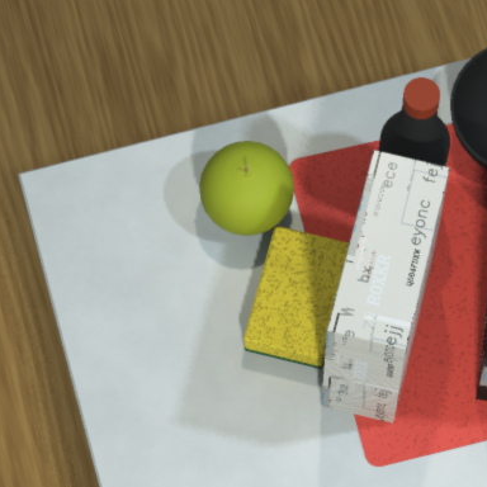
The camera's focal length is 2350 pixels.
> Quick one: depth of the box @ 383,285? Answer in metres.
Roughly 1.88 m from the viewpoint.
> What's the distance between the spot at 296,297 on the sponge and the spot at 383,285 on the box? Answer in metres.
It comes to 0.19 m.
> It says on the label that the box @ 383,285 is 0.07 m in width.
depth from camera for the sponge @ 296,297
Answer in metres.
2.14 m.
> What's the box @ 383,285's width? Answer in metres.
0.07 m wide.
